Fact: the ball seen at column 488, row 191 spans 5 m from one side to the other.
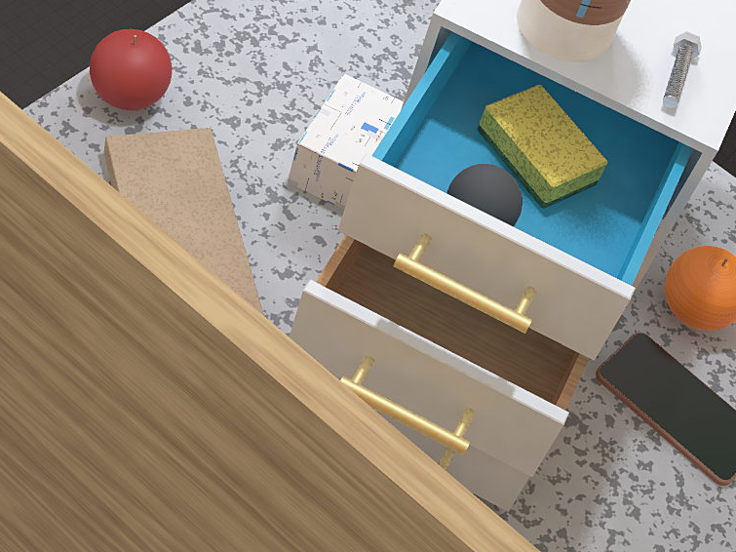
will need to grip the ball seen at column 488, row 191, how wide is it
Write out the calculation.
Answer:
5 m can't be right, so I'll go by the picture.
Depth ≈ 114.0 cm
Endpoints: (459, 173), (521, 204)
Apparent size = √((521 − 459)² + (204 − 173)²) = 69 px
Focal length ≈ 1560 px
Physical size = depth × apparent size / focal length = 114.0 × 69 / 1560 = 5.0 cm
